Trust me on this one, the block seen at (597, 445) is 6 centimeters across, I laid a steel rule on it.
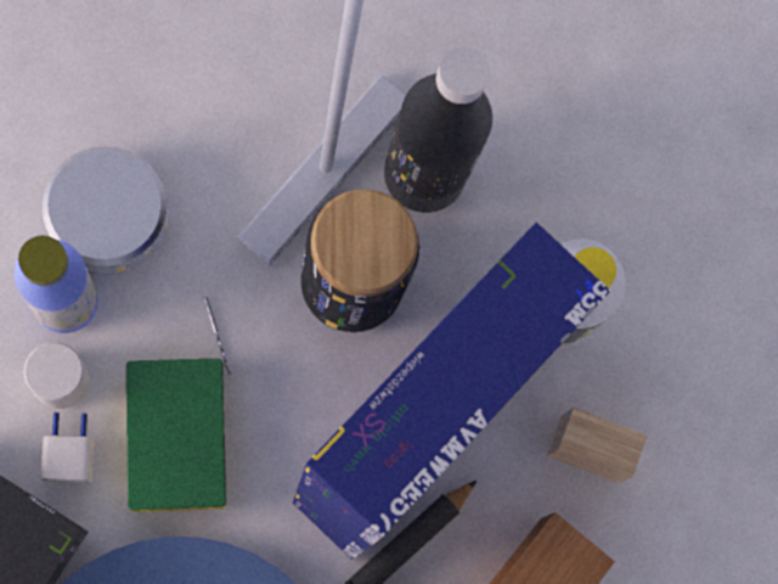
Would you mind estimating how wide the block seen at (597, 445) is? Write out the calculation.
True size = 6.0 cm, as given
No estimate is needed, so the answer is 6.0 cm.
